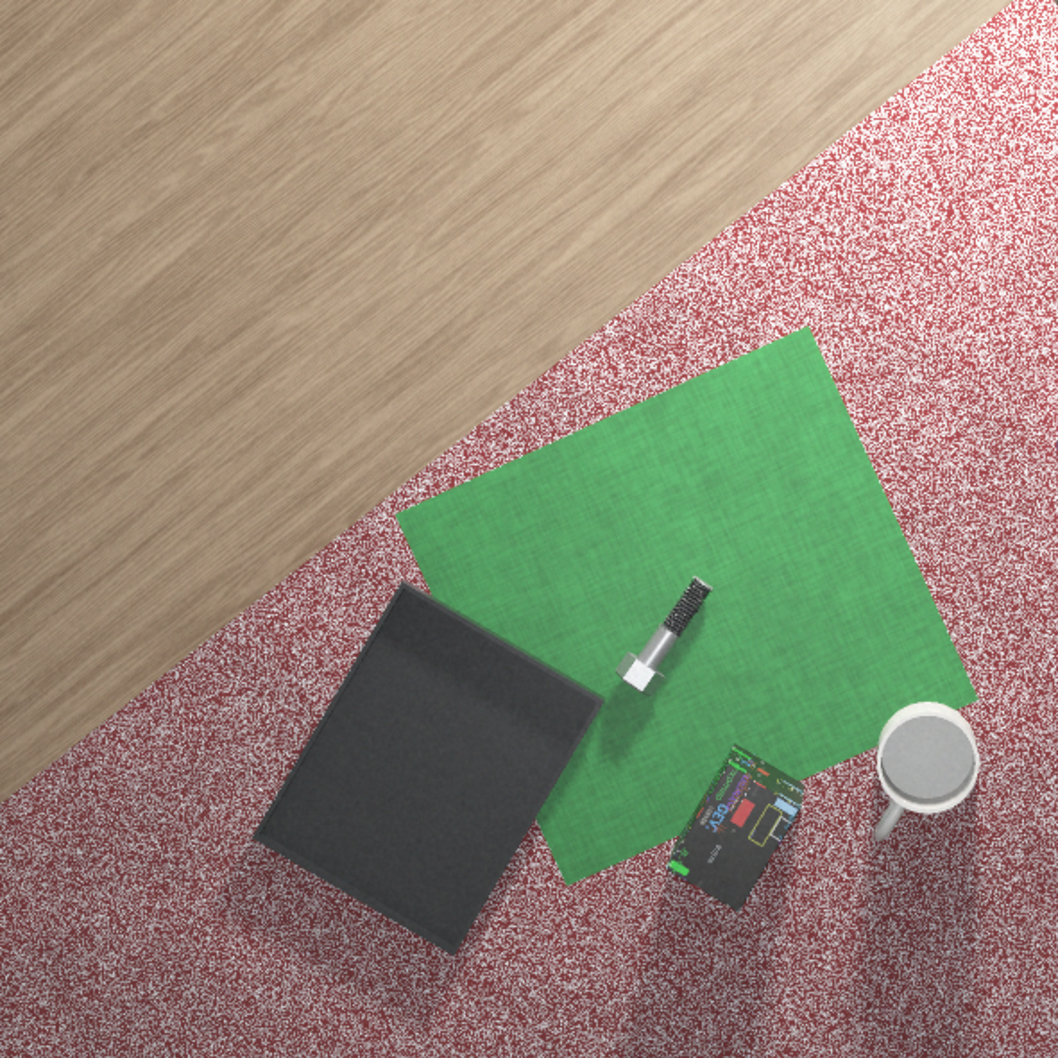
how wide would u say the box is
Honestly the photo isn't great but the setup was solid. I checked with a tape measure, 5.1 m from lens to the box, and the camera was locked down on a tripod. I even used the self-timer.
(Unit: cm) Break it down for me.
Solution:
Distance from the camera ≈ 510.0 cm (as stated)
Opposite edges: (698, 804), (775, 850)
Size in the image = √((775 - 698)² + (850 - 804)²) = 90 px
Focal length ≈ 4980 px
Actual size = distance from the camera · size in the image / focal length = 510.0 · 90 / 4980 = 9.2 cm
